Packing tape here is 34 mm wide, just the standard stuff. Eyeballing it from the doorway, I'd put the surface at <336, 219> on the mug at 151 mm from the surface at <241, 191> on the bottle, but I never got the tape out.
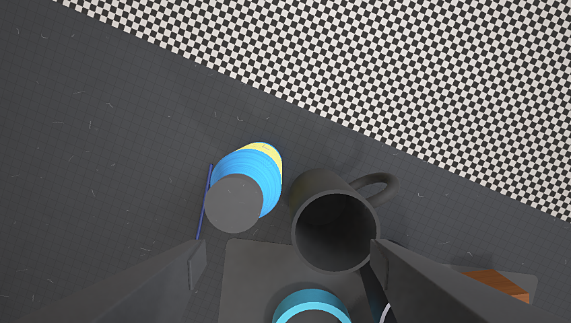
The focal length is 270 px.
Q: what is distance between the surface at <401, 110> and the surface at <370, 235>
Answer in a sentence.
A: That's roughly 1064 mm.
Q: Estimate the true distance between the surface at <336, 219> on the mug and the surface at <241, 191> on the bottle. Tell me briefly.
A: Looks like 184 mm.
